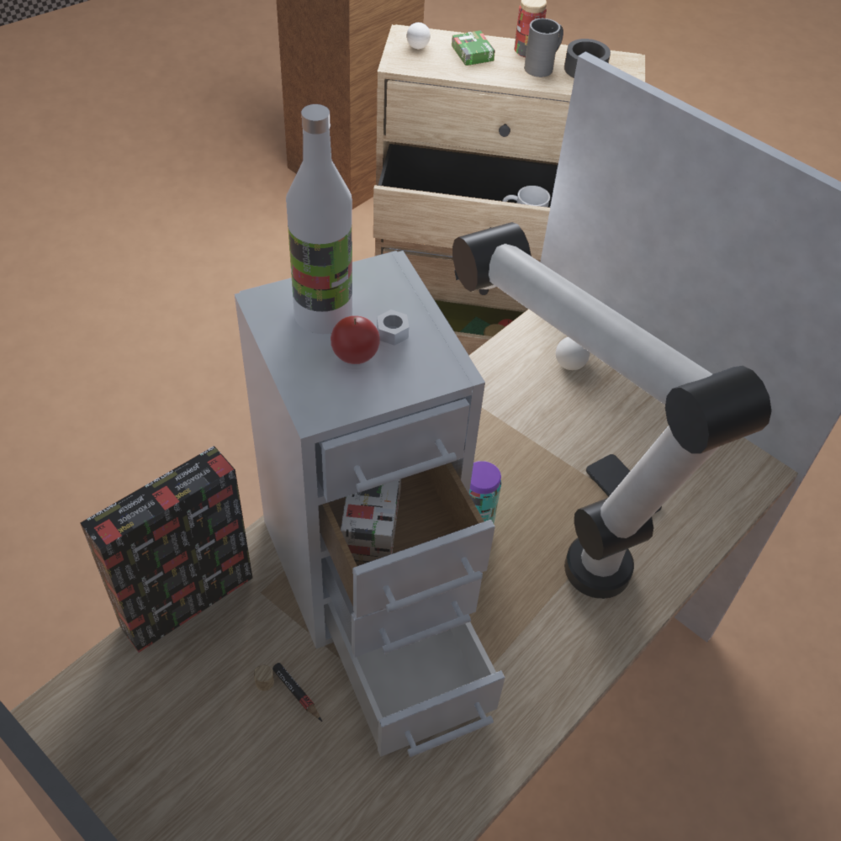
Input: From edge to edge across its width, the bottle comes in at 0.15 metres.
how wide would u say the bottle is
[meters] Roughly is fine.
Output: 0.15 metres
